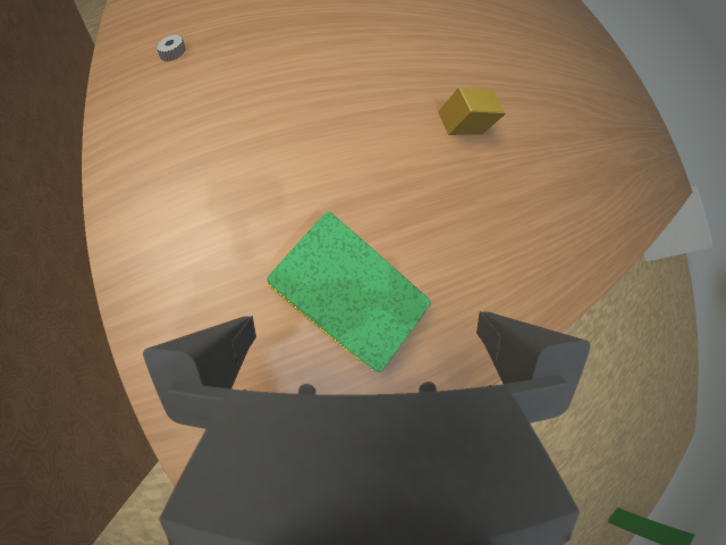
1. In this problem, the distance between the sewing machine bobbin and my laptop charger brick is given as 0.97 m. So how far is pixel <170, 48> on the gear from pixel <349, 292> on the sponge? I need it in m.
0.298
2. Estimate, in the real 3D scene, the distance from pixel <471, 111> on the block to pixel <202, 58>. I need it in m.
0.27
